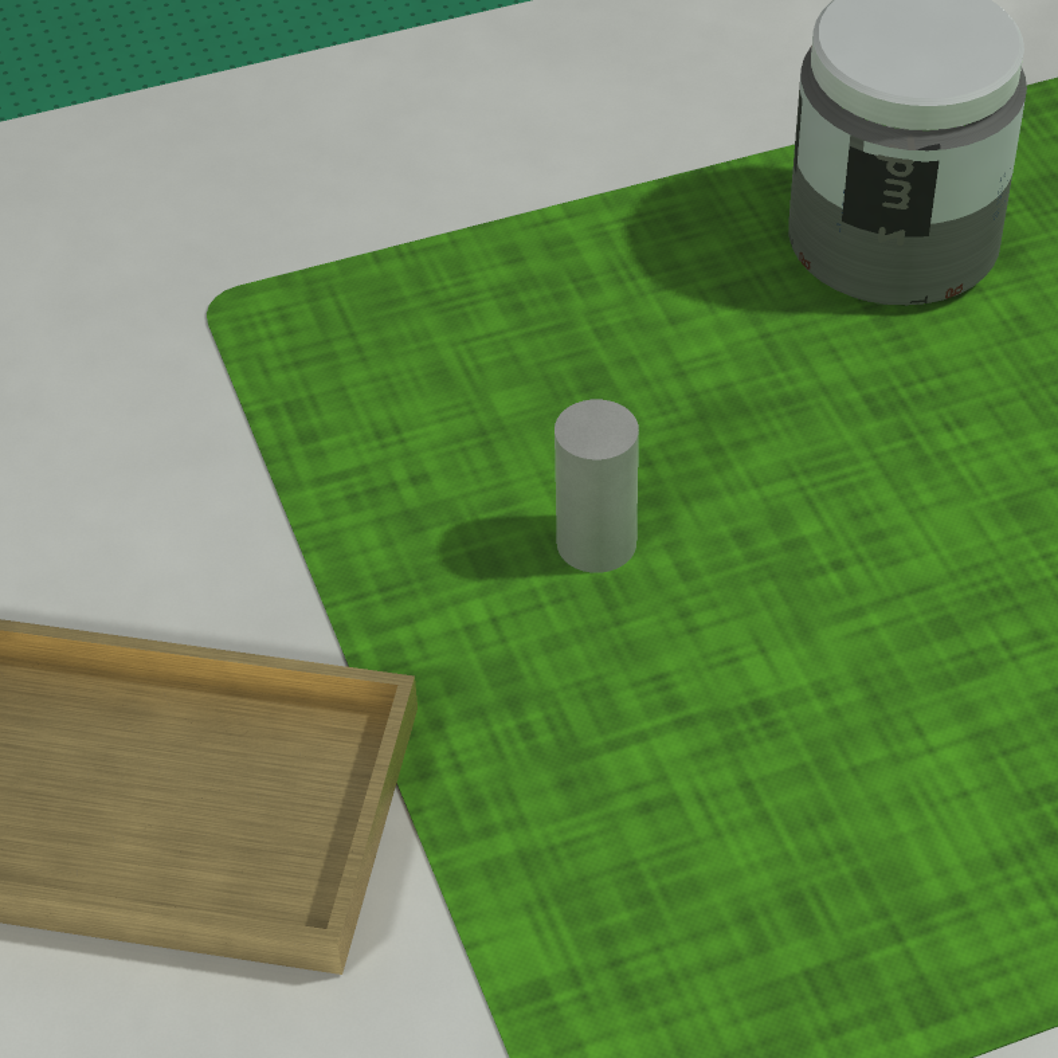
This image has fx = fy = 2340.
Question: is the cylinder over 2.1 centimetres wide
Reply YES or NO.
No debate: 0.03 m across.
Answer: YES

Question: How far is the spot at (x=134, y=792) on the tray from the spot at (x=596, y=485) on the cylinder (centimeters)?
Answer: 20 centimetres

